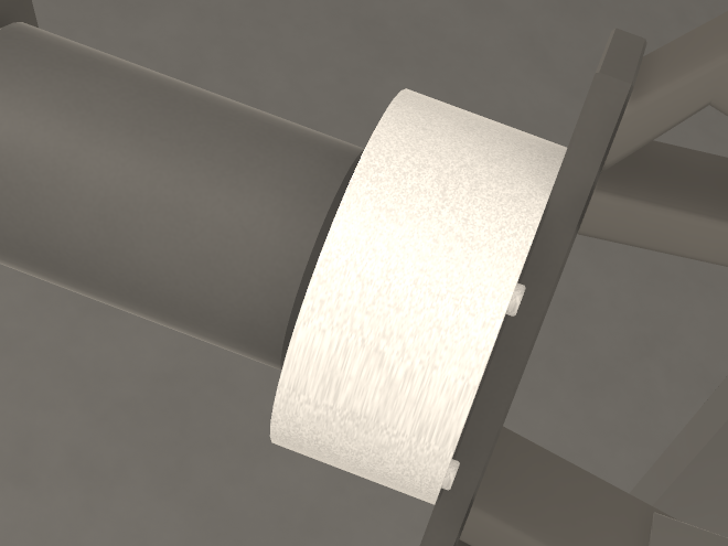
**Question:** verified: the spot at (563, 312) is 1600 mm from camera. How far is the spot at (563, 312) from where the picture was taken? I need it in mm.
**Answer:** 1600

